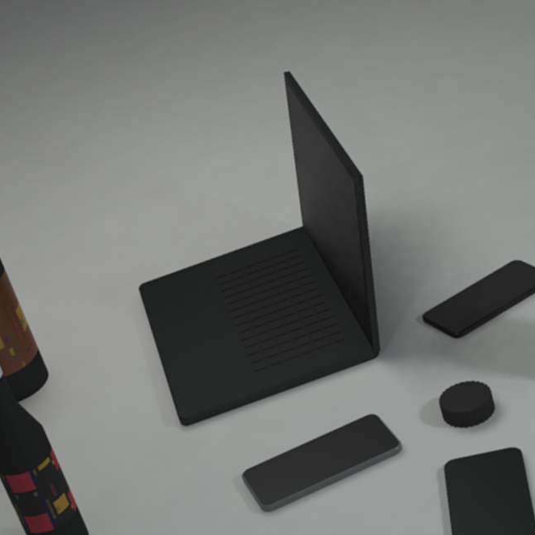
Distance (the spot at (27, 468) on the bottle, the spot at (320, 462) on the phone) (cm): 30
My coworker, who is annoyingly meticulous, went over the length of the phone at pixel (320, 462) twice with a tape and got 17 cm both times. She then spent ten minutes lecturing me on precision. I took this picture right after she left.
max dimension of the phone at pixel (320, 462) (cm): 17
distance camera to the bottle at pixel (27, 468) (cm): 163
